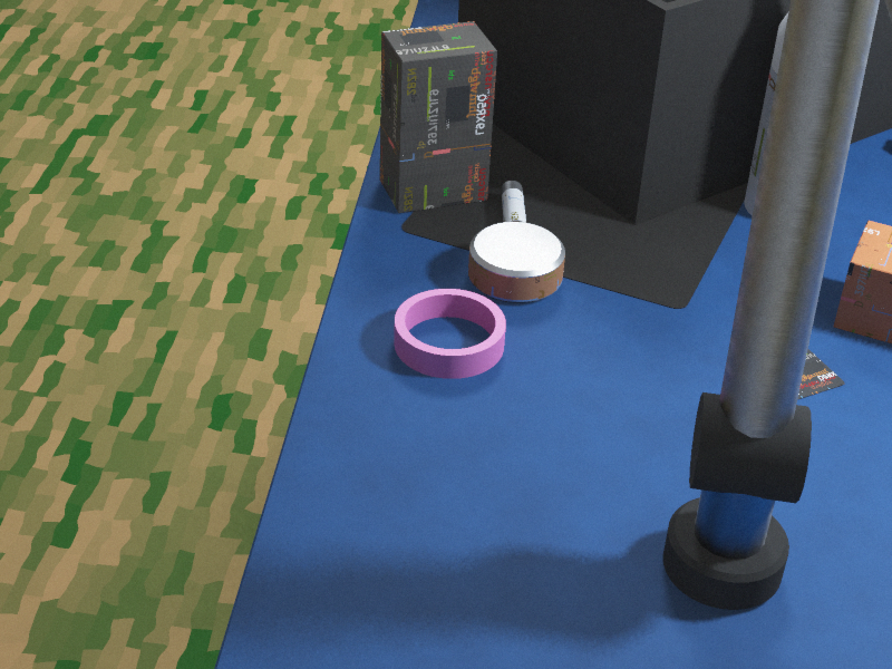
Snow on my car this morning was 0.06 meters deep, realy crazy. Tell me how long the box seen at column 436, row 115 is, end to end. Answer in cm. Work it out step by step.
Distance ≈ 133.4 cm
Opposite edges: (438, 26), (438, 206)
Size in pixels = 206 - 26 = 180 px
Focal length ≈ 1420 px
True size = distance × size in pixels / focal length = 133.4 × 180 / 1420 = 16.9 cm
